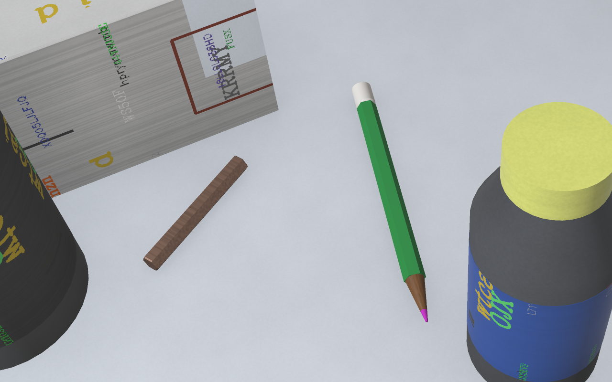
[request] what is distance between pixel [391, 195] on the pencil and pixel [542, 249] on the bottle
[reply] I'd say 11.9cm.
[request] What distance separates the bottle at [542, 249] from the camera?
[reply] Looks like 25.1cm.
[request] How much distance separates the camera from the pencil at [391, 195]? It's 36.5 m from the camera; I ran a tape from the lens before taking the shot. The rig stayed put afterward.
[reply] 36.5 m can't be right. It looks like about 36.5cm.
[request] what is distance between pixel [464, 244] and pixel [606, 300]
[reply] I get 8.9cm.
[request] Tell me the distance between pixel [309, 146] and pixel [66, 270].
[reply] It's about 11.4cm.
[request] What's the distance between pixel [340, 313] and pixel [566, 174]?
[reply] Roughly 13.2cm in a straight line.
